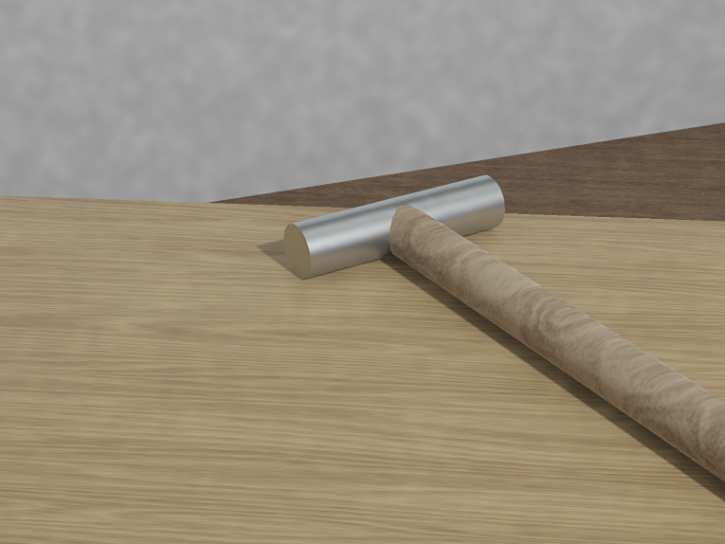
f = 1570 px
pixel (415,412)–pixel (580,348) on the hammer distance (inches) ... 2.8
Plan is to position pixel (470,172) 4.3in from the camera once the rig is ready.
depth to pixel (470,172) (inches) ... 125.8
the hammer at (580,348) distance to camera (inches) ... 24.9
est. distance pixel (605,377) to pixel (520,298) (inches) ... 2.5
